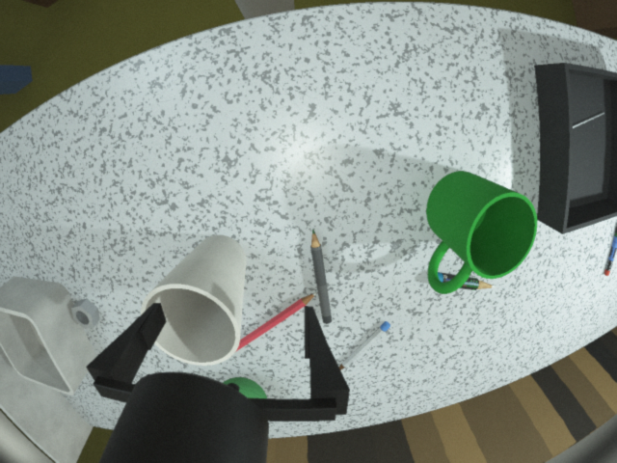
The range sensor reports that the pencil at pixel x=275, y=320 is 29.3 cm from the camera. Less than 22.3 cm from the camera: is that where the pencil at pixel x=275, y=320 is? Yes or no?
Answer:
No
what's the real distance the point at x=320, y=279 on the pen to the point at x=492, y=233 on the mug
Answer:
Approx. 16.9 cm
